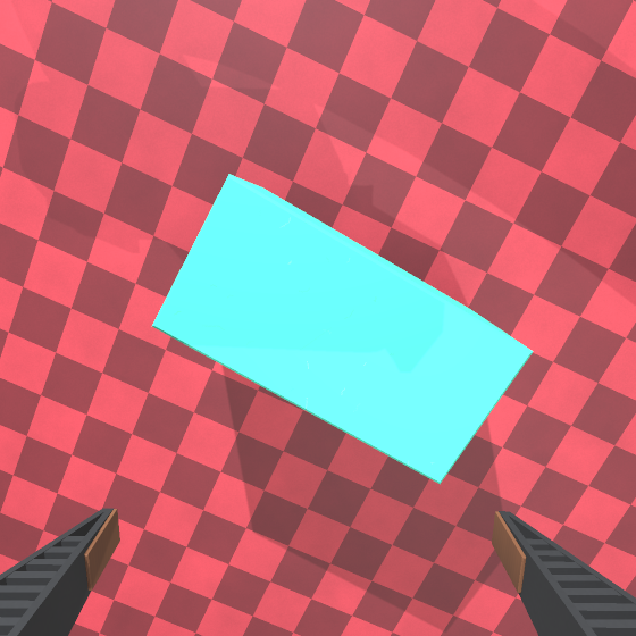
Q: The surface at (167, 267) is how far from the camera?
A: 256 millimetres
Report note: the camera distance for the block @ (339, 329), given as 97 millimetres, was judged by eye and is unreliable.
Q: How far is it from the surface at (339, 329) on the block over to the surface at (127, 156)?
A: 154 millimetres
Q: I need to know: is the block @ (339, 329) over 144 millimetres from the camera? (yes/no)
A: yes
